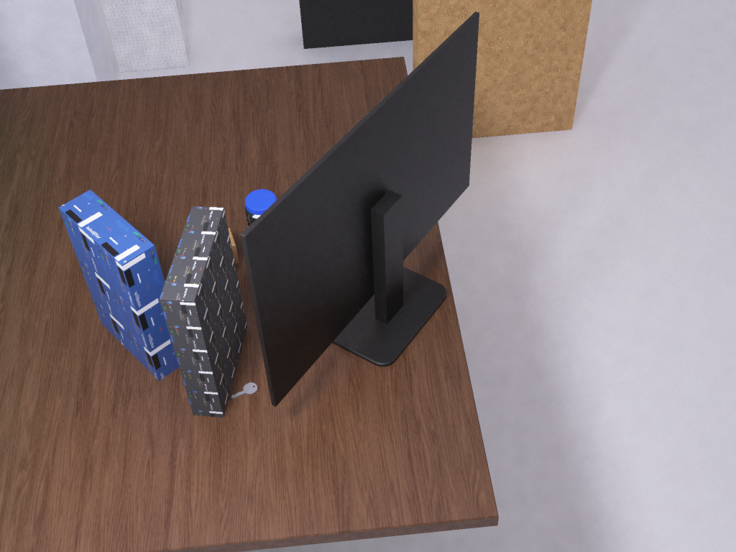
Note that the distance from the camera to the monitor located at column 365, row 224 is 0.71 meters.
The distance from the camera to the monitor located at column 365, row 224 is 0.71 meters.
